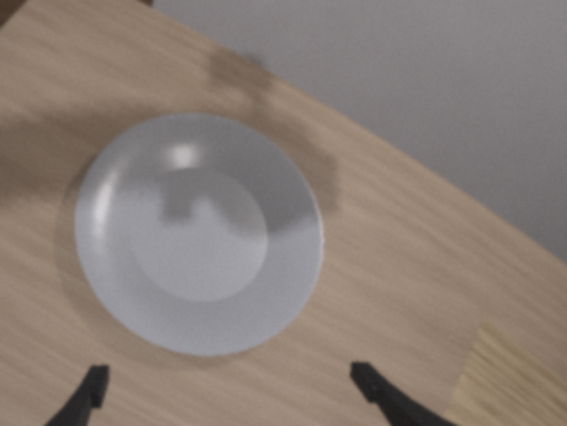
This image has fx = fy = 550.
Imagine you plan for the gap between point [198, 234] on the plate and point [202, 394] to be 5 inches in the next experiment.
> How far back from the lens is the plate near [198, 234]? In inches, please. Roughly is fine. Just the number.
15
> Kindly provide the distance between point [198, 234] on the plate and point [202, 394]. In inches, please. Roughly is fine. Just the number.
4
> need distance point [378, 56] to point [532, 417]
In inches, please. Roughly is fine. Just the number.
21
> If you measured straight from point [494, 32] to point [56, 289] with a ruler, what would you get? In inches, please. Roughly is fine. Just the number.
24
